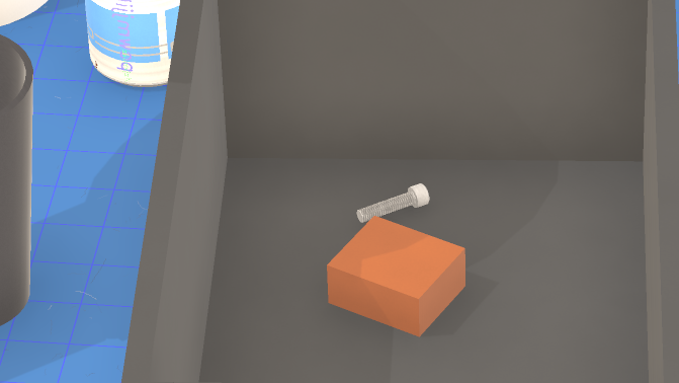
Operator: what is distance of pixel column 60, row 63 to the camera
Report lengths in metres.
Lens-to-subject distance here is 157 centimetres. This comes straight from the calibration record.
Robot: 1.57 meters.
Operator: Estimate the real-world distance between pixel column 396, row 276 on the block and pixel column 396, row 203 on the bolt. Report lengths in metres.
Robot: About 0.07 meters.
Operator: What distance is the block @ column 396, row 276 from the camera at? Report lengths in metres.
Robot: About 1.41 meters.
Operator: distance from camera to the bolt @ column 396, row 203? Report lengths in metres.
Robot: About 1.47 meters.
